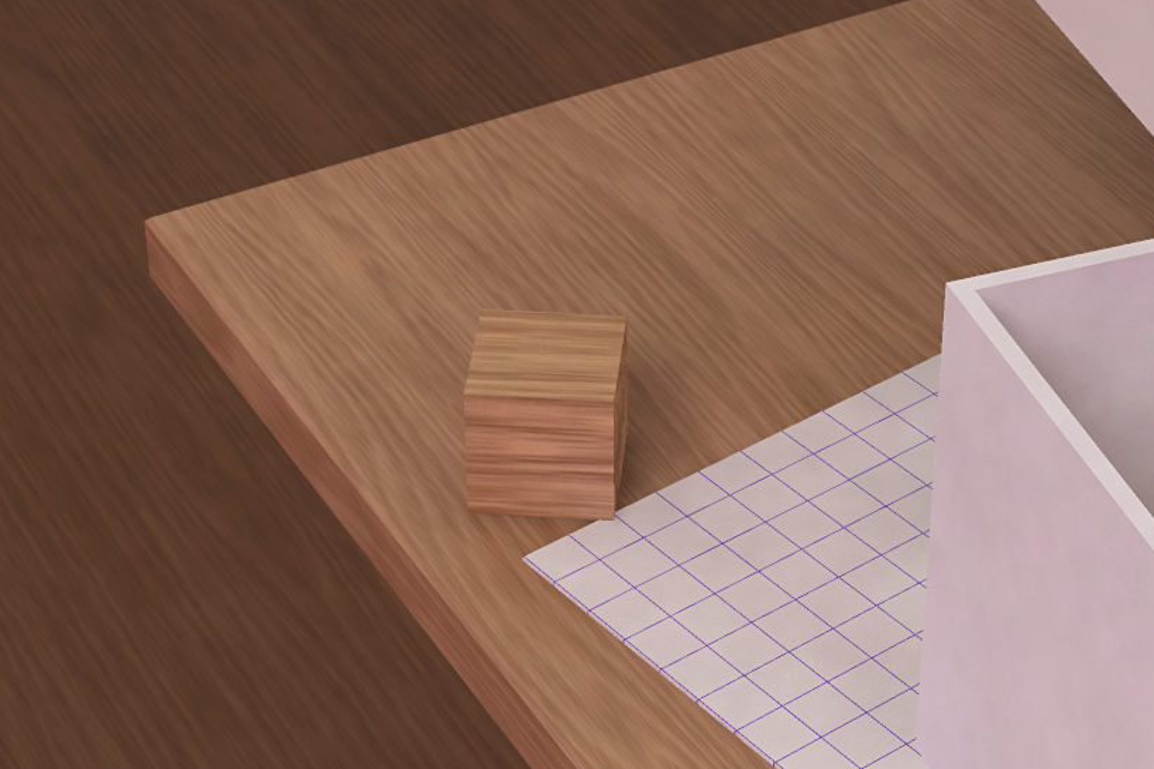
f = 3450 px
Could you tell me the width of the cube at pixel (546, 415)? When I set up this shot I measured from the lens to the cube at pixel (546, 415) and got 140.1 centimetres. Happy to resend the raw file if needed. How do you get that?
Distance from the camera = 140.1 cm (your figure)
Edges: (465, 411), (625, 418)
Size in pixels = sqrt((625 - 465)**2 + (418 - 411)**2) = 160 px
True size = distance from the camera * size in pixels / focal length = 140.1 * 160 / 3450 = 6.5 cm
